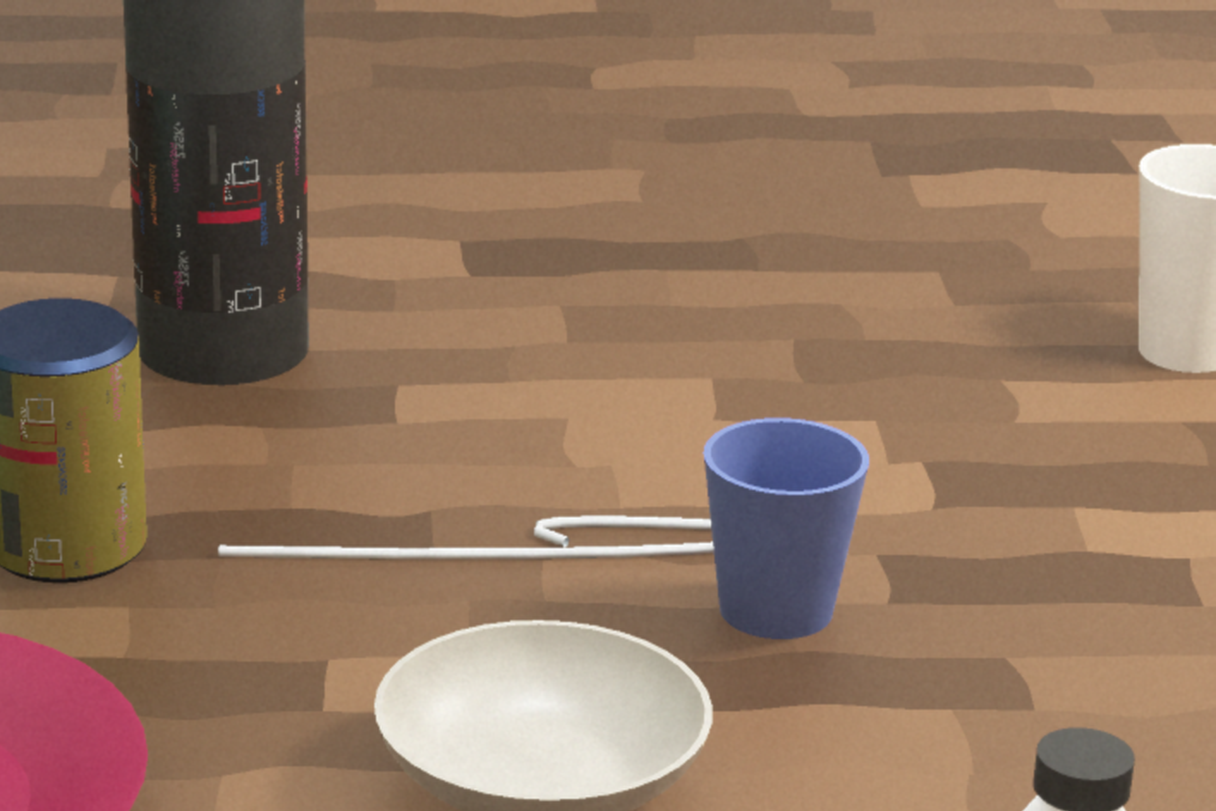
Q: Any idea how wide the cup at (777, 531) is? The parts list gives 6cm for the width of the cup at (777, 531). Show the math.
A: True size = 6.0 cm (as stated)
There's nothing to calculate: the width is 6.0 cm.
